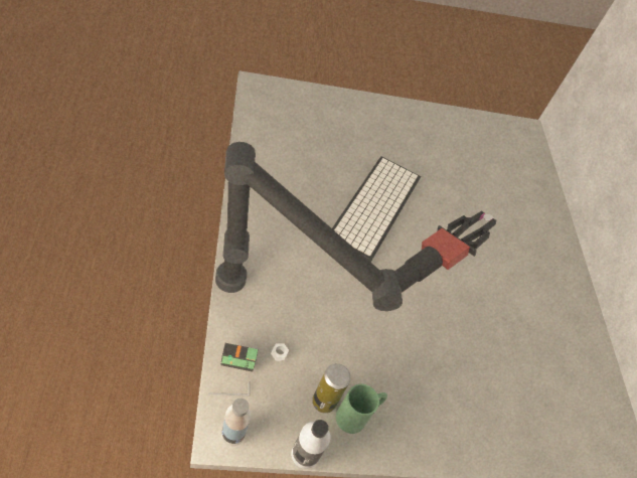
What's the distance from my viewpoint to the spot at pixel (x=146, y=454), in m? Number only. 2.049
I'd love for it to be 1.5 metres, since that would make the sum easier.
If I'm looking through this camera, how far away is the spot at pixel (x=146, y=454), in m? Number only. 2.049
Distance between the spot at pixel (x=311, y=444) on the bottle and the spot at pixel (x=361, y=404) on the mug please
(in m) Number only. 0.198
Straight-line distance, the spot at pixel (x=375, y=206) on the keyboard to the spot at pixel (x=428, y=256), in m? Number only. 0.5
